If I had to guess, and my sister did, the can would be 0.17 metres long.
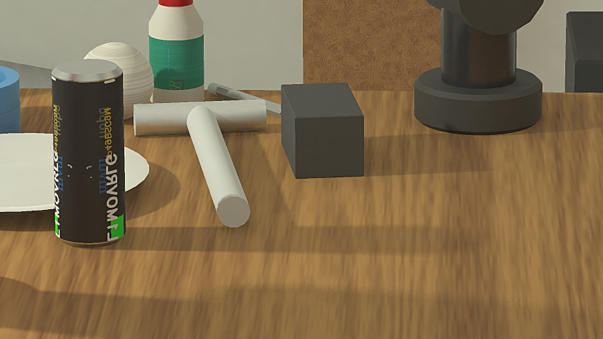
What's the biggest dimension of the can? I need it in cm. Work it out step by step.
Distance ≈ 228.8 cm
Endpoints: (86, 58), (91, 247)
Apparent size = √((91 − 86)² + (247 − 58)²) = 189 px
Focal length ≈ 3070 px
Actual size = distance × apparent size ÷ focal length = 228.8 × 189 ÷ 3070 = 14.1 cm
